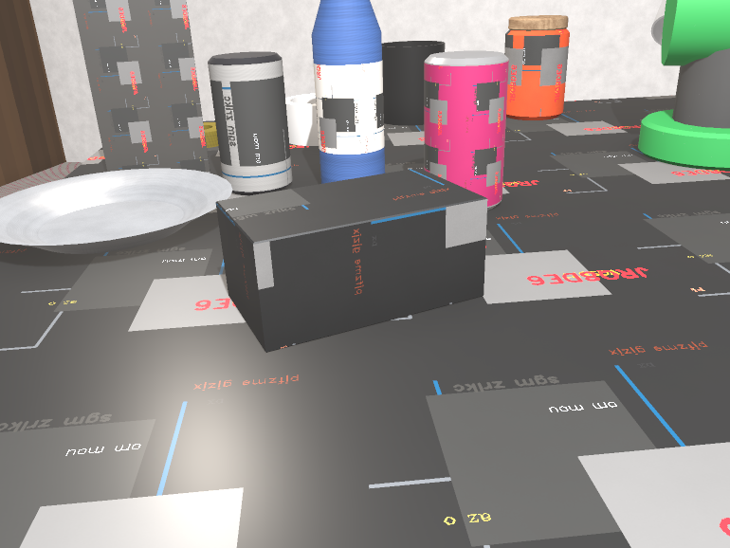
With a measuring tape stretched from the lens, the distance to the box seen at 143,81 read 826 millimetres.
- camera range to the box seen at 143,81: 826 millimetres
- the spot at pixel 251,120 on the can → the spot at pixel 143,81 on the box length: 167 millimetres
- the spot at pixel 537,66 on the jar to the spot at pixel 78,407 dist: 979 millimetres
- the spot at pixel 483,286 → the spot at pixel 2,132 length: 5607 millimetres
